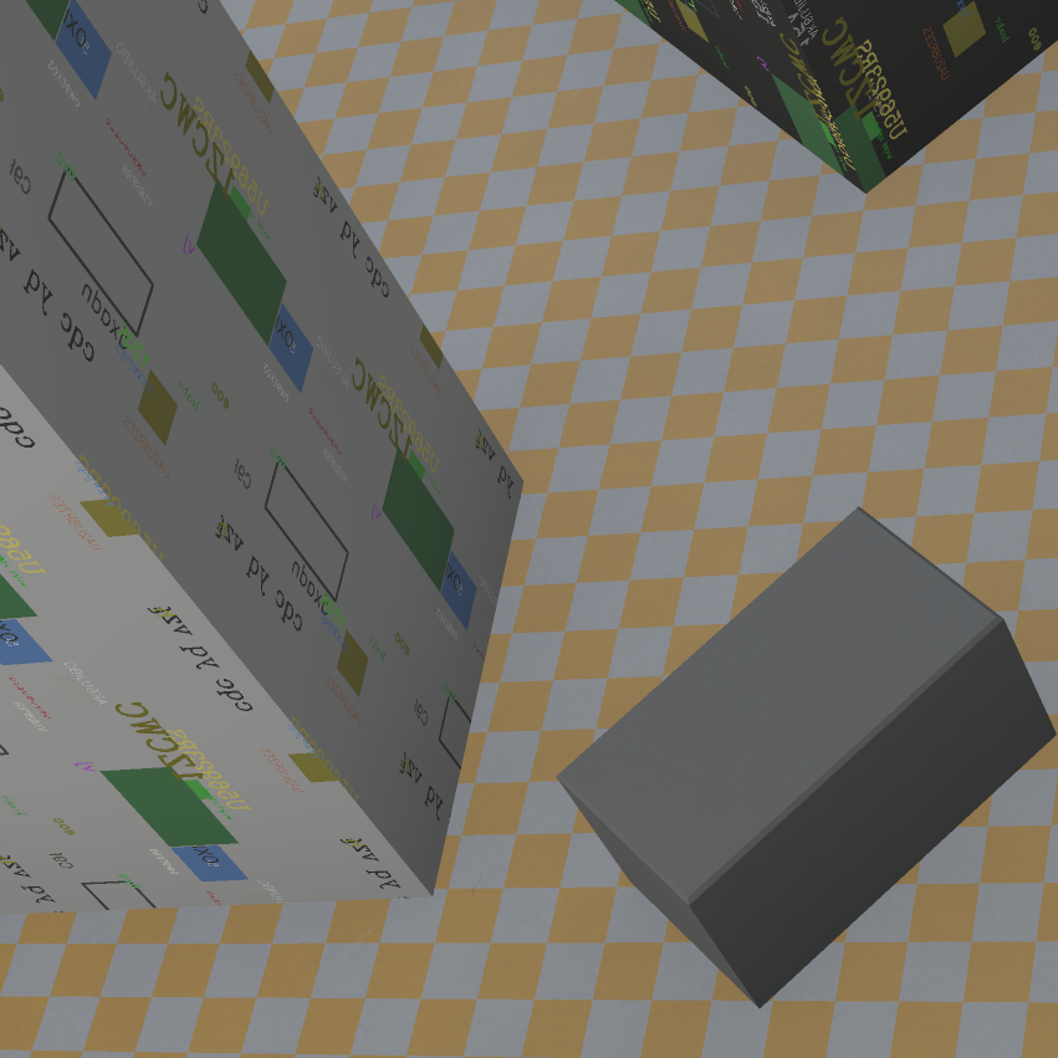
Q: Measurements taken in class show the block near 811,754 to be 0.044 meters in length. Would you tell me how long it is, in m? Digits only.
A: 0.044
